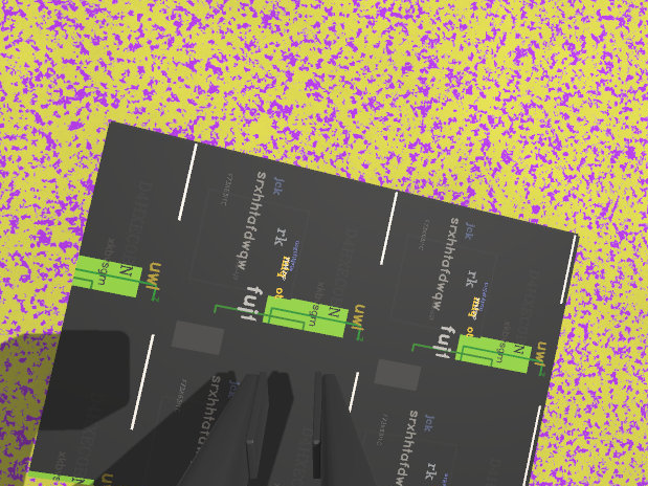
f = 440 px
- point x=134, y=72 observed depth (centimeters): 17.4
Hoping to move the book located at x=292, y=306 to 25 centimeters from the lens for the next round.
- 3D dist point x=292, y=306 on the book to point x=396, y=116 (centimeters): 9.2
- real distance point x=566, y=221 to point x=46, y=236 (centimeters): 21.8
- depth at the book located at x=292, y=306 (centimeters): 15.9
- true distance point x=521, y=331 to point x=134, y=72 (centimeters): 18.2
